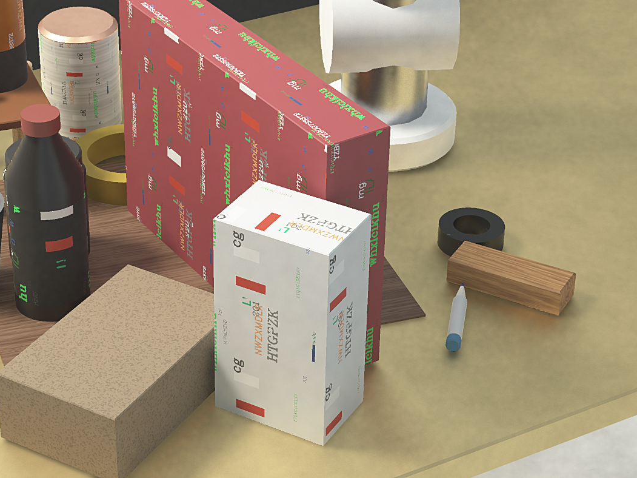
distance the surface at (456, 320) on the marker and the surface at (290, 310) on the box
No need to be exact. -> It's about 0.2 metres.
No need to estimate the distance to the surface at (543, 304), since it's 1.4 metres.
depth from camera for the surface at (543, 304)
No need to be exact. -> The camera is 1.4 metres from the surface at (543, 304).
